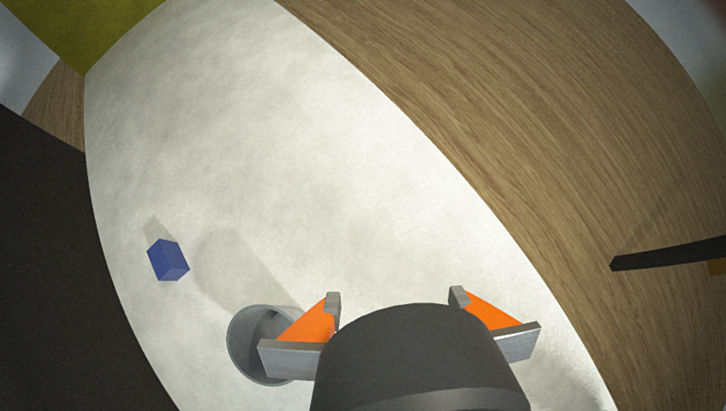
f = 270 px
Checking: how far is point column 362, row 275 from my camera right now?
The depth is 307 mm.
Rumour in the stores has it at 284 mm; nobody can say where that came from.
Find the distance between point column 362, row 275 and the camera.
Its depth is about 307 mm.
